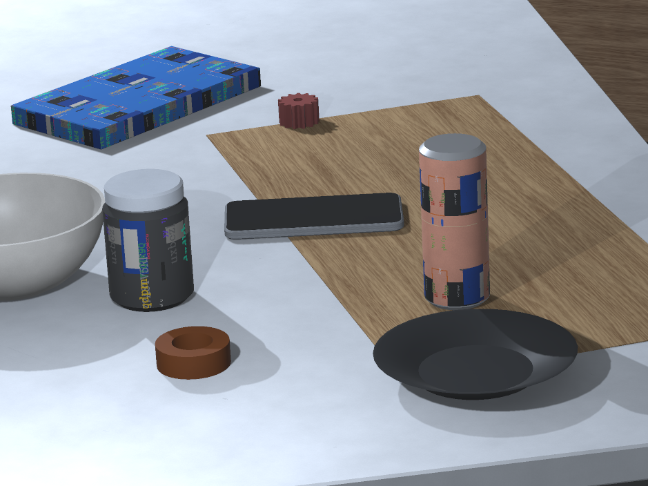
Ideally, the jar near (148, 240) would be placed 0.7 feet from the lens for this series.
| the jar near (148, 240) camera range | 7.2 feet |
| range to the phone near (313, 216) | 7.8 feet |
